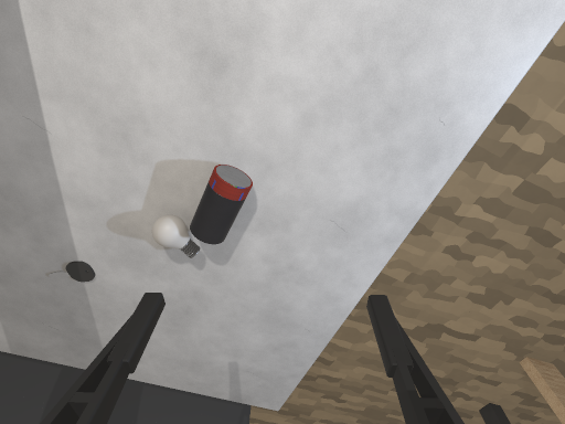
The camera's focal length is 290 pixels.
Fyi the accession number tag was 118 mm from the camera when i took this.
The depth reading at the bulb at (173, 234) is 251 mm.
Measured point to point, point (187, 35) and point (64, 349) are 418 mm apart.
